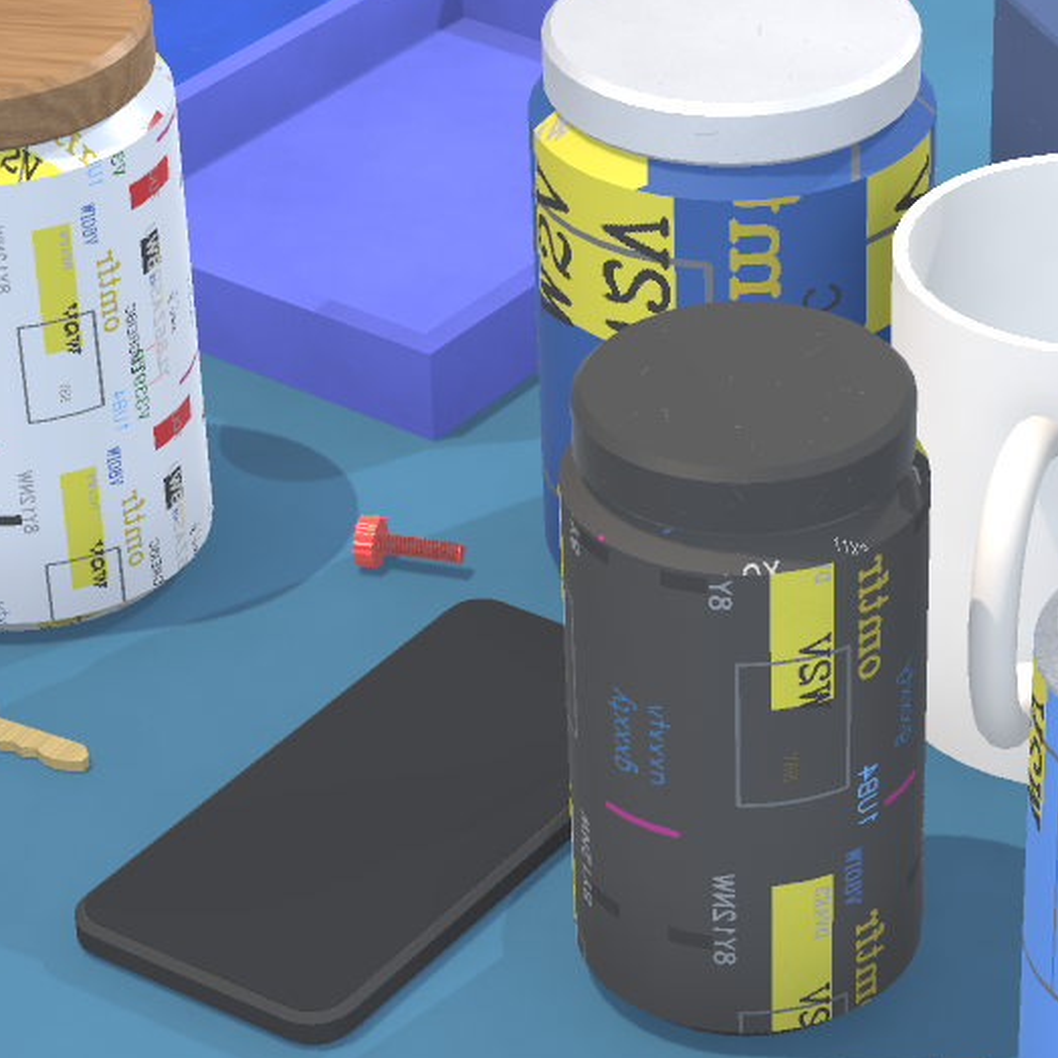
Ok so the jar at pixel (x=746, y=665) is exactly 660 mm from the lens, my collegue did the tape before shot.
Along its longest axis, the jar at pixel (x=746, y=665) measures 122 mm.
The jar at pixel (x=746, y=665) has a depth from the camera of 660 mm.
